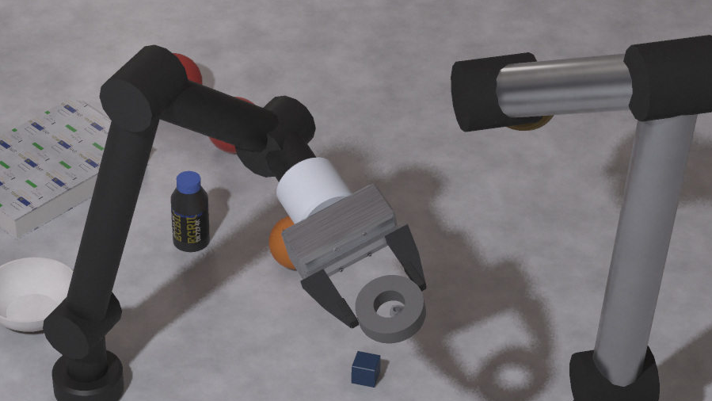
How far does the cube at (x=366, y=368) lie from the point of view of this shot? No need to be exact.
2.4 m.
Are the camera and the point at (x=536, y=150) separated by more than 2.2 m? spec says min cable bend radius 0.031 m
Yep.
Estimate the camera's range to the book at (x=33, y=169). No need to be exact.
2.7 m.
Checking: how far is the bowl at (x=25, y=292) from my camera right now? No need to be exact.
2.5 m.
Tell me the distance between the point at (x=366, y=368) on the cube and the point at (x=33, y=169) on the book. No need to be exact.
0.6 m.
